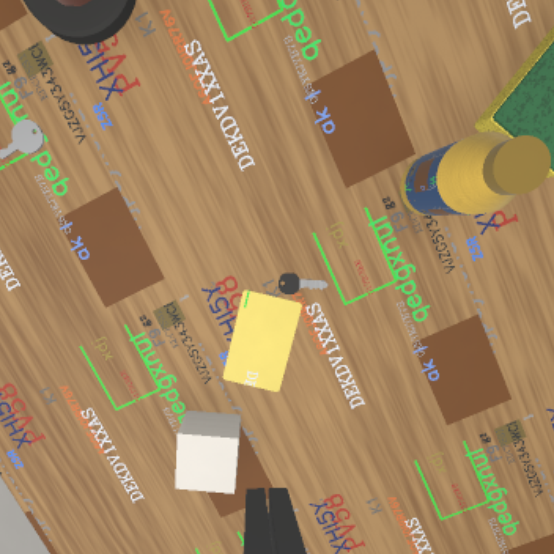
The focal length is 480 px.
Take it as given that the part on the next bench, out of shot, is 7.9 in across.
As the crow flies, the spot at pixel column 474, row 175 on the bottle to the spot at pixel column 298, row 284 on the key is 6.7 in.
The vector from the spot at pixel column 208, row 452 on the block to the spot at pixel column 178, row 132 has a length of 10.6 in.
